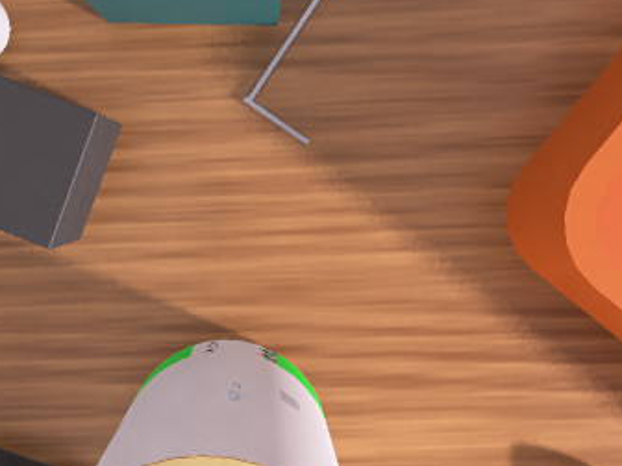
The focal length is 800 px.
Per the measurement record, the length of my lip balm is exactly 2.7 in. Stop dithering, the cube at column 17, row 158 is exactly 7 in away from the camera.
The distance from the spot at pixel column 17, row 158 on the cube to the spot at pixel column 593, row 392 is 6.4 in.
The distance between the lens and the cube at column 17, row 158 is 7 in.
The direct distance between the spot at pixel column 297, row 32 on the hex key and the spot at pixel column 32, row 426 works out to 5.1 in.
